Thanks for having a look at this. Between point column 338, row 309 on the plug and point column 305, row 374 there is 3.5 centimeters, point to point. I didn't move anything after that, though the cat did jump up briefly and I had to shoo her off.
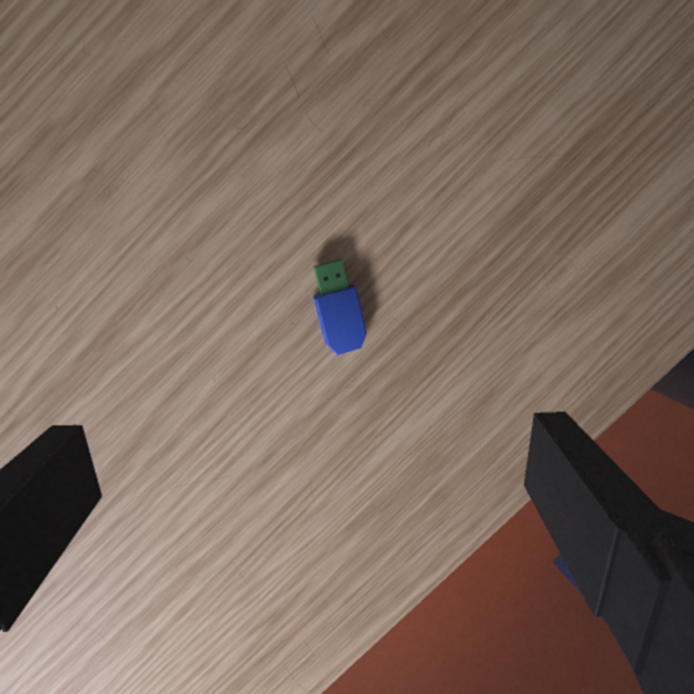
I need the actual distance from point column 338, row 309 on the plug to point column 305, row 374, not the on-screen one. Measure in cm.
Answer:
3.5 centimeters
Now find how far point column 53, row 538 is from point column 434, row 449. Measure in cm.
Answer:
roughly 17.8 centimeters
